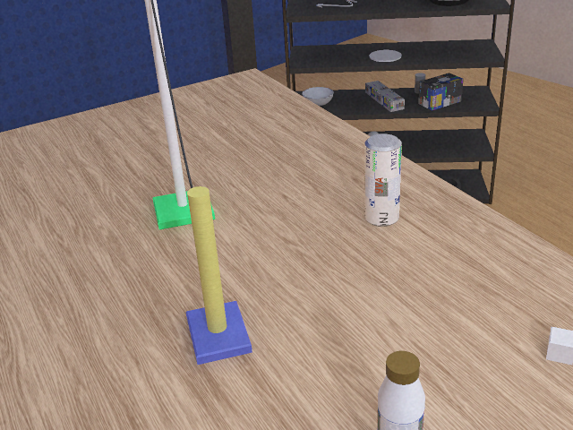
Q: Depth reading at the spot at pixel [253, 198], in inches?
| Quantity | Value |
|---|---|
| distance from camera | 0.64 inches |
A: Roughly 45.8 inches. The 0.64 inches figure must have the wrong number or unit.
